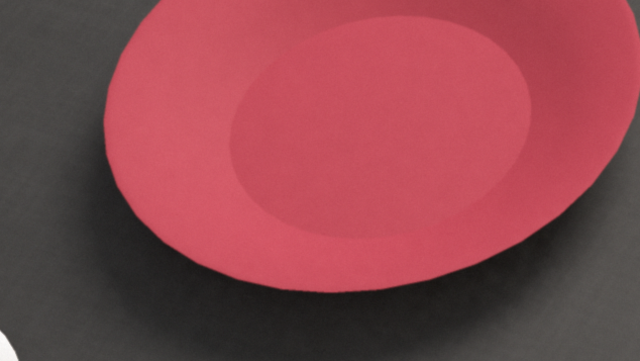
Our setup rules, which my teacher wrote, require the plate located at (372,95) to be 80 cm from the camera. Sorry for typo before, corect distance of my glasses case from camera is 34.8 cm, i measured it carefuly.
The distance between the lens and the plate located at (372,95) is 111.7 cm.
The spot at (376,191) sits 108.4 cm from the camera.
